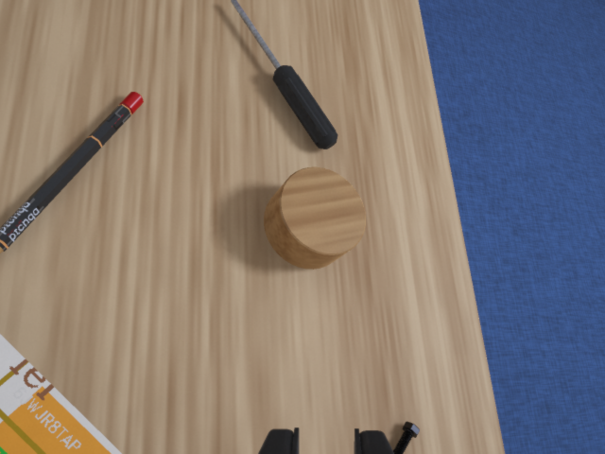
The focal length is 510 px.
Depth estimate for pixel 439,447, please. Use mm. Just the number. 265
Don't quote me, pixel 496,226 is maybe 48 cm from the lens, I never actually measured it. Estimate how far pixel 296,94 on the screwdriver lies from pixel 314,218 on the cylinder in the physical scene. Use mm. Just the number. 84
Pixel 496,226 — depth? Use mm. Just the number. 1299
